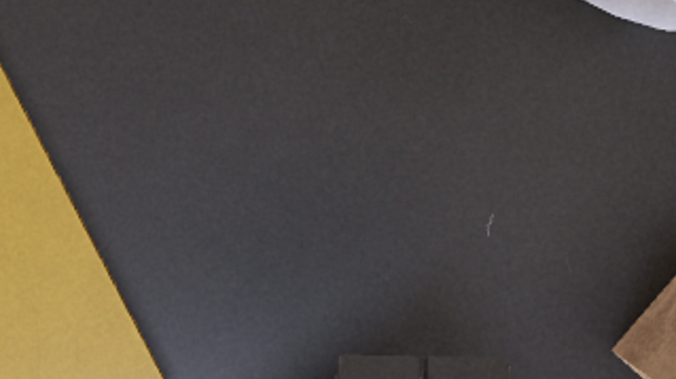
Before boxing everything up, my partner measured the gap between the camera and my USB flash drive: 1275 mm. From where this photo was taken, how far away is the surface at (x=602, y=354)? roughly 168 mm
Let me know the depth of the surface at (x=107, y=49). roughly 154 mm
